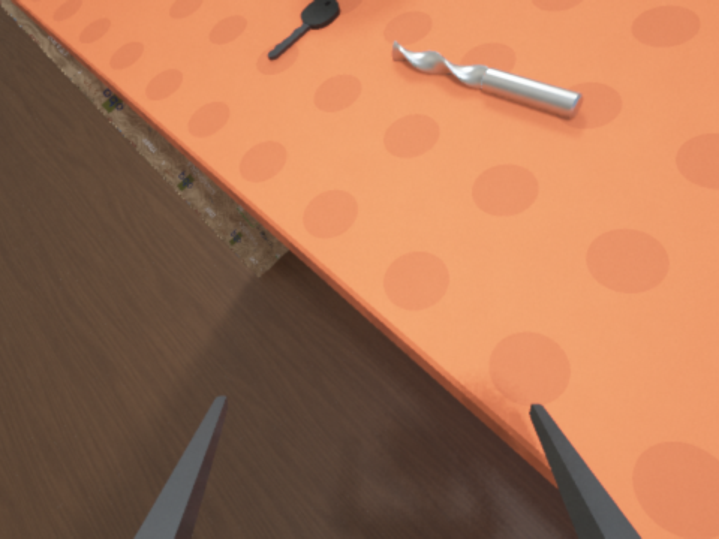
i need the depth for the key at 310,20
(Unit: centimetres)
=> approximately 31.3 cm
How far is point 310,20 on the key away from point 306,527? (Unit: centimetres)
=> approximately 76.9 cm
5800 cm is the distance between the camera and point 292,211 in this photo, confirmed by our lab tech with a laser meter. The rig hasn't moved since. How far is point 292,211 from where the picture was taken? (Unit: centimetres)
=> It looks closer to 25.2 cm, so I'd double-check that 5800 cm.
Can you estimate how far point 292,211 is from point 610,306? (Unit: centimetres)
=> approximately 14.4 cm
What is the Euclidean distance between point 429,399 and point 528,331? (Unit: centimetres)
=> approximately 70.8 cm
